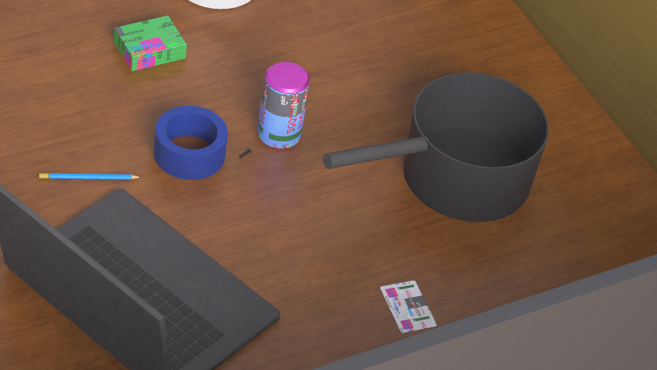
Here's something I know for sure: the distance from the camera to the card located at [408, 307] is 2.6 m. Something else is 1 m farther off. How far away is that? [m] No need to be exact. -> 3.6 m.
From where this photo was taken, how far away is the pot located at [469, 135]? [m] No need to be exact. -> 2.9 m.
